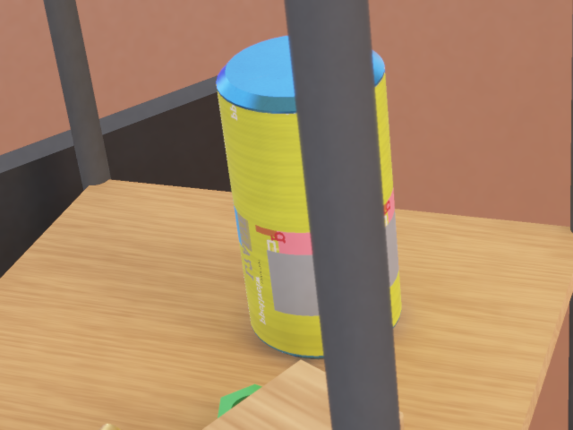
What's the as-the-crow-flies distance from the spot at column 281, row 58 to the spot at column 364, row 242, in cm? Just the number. 25.7
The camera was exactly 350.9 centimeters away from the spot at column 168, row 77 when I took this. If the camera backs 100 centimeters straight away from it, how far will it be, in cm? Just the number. 450.9
